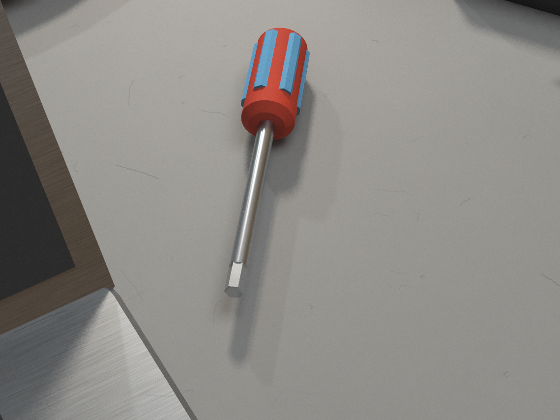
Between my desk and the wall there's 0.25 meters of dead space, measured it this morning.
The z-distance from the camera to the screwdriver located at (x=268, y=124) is 0.39 meters.
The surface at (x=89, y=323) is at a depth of 0.34 meters.
